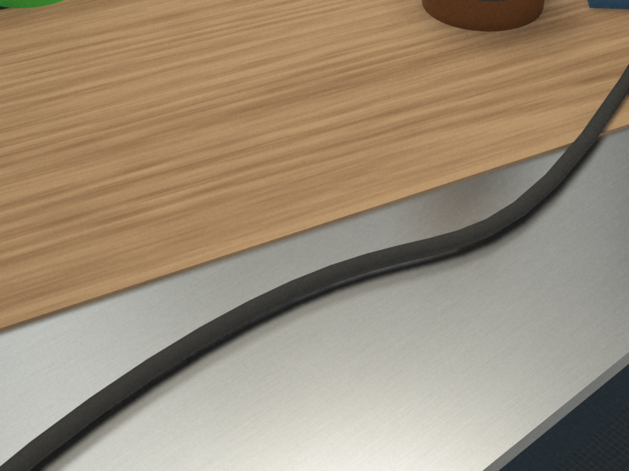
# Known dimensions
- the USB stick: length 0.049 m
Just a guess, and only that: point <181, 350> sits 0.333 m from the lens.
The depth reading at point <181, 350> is 0.289 m.
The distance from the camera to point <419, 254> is 0.323 m.
